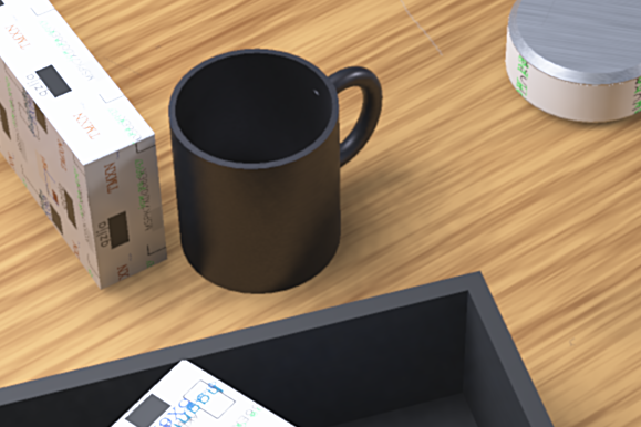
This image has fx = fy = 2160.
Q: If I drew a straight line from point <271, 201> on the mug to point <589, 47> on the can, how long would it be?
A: 20.6 cm
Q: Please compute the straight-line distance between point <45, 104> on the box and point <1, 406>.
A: 16.3 cm
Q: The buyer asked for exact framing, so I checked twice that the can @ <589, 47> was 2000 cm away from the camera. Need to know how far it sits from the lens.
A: It looks closer to 108.3 cm, so I'd double-check that 2000 cm.
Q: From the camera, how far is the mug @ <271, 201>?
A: 97.6 cm
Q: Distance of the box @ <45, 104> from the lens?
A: 98.6 cm
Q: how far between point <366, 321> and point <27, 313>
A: 18.5 cm
